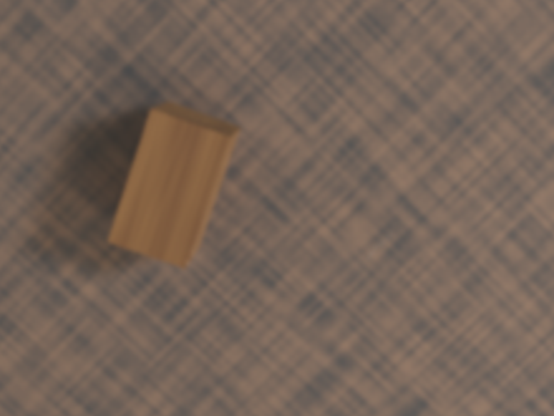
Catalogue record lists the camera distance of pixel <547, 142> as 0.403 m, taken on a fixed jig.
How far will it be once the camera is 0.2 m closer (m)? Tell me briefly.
That would be 0.203 m.

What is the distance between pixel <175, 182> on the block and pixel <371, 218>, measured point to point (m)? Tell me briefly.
Straight line: 0.106 m.

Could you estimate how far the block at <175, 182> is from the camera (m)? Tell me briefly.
It's 0.388 m away.

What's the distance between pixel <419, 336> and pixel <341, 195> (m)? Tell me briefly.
Straight line: 0.09 m.

